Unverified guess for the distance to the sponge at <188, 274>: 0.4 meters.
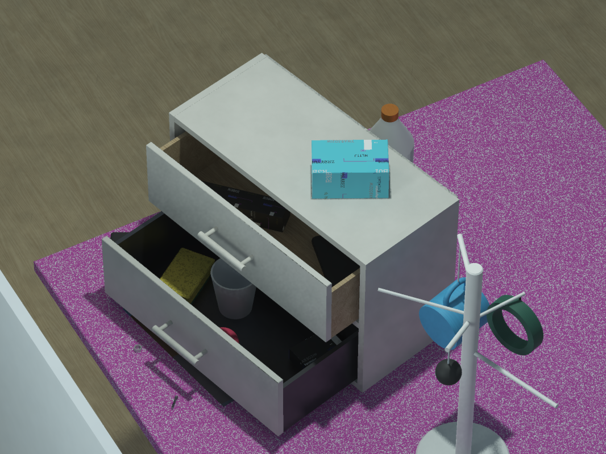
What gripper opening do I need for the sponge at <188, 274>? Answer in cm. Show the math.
Distance from the camera ~ 550.5 cm
Opposite edges: (172, 261), (205, 283)
Size in pixels = sqrt((205 - 172)**2 + (283 - 261)**2) = 40 px
Focal length ~ 3130 px
Actual size = distance from the camera * size in pixels / focal length = 550.5 * 40 / 3130 = 7.0 cm
